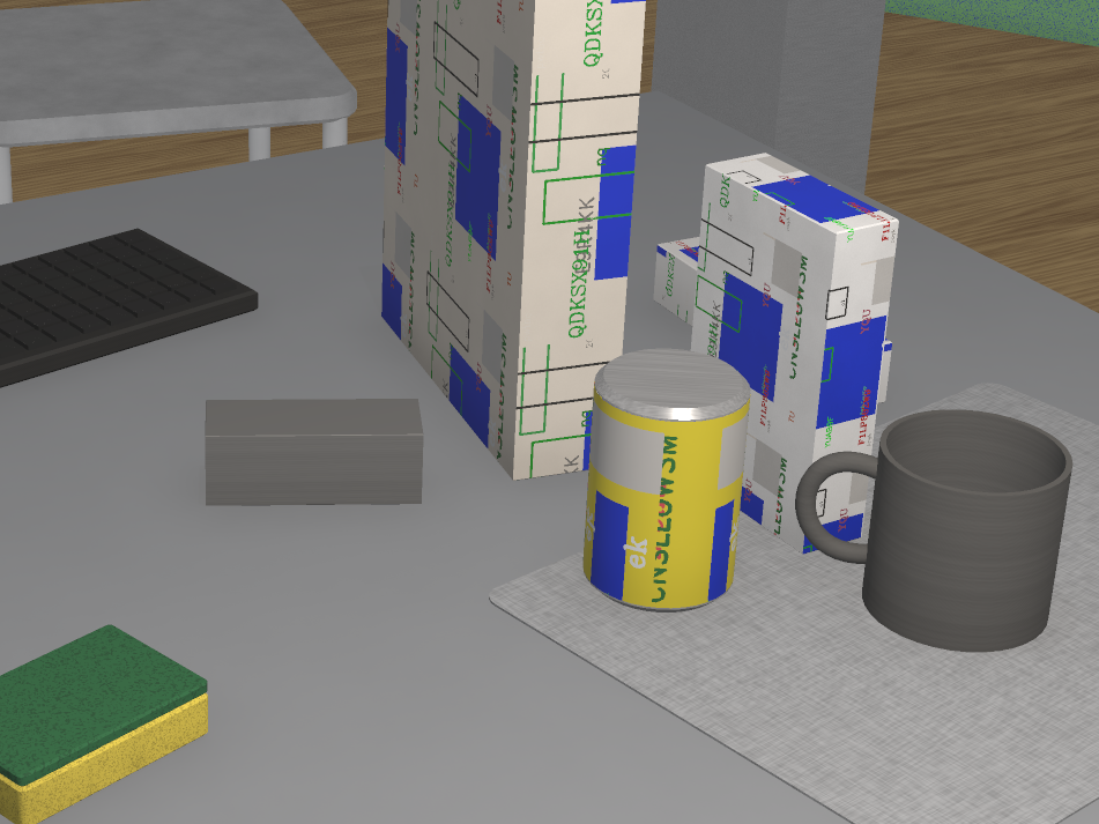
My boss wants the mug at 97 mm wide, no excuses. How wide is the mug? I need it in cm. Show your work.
Distance from the camera ≈ 114.4 cm
Opposite edges: (795, 504), (1059, 545)
Apparent size = sqrt((1059 - 795)^2 + (545 - 504)^2) = 267 px
Focal length ≈ 2400 px
True size = distance from the camera * apparent size / focal length = 114.4 * 267 / 2400 = 12.7 cm
